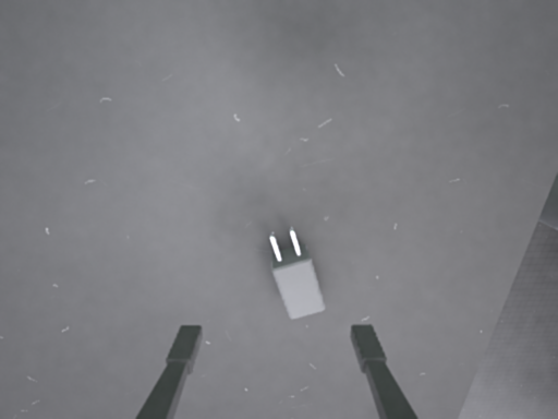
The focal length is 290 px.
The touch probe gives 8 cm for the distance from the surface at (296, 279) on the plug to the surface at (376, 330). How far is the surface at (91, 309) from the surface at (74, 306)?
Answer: 0.9 cm
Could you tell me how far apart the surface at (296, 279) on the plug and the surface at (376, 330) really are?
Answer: 8 cm
